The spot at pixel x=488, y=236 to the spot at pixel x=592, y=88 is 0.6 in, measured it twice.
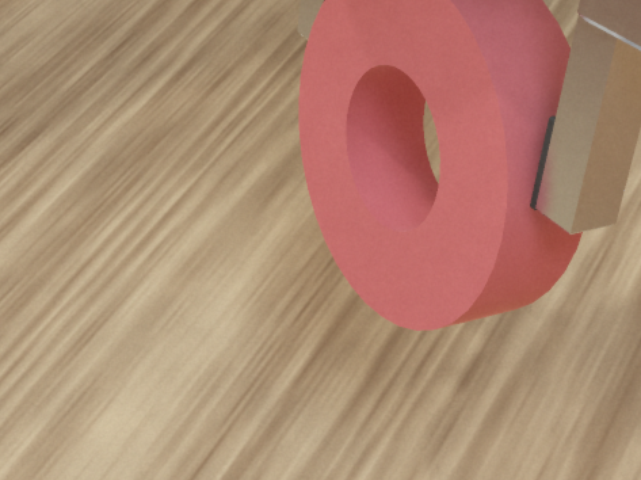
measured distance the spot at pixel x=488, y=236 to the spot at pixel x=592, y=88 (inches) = 0.6
